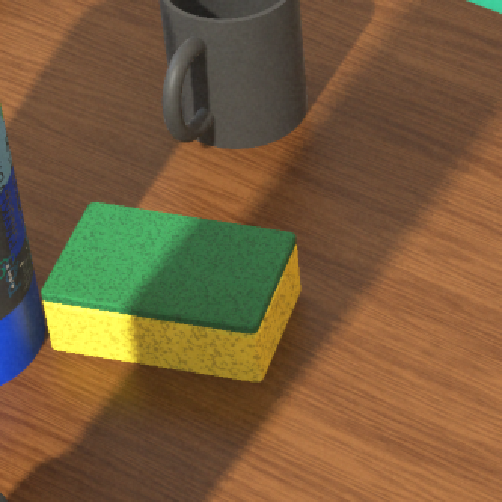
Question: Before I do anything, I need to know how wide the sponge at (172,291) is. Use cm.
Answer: ~7.8 cm

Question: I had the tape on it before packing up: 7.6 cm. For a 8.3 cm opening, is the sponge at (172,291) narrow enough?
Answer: yes

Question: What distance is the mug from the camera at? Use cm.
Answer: ~115.7 cm

